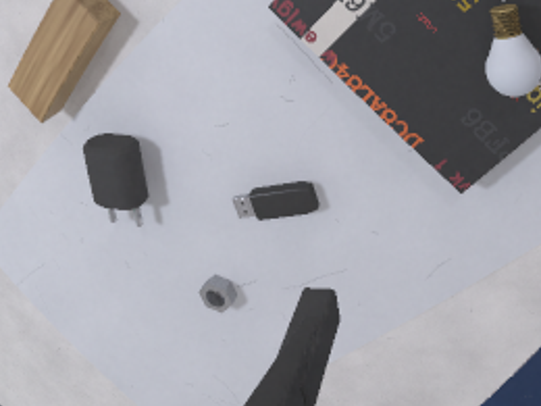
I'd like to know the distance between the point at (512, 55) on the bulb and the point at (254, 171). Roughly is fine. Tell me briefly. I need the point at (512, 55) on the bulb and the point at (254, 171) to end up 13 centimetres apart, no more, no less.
That's roughly 16 centimetres.
